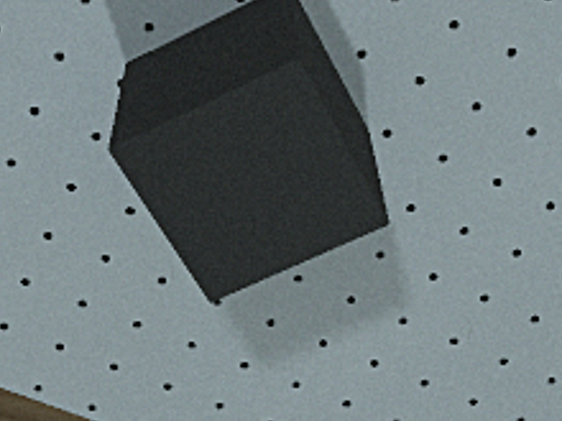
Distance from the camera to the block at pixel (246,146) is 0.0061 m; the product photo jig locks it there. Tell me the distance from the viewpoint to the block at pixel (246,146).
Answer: I think there's been a mix-up: it looks like 0.203 m, not 0.0061 m.
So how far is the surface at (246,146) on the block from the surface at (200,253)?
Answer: I'd say 0.024 m.
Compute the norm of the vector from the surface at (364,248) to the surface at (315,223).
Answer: That's roughly 0.051 m.
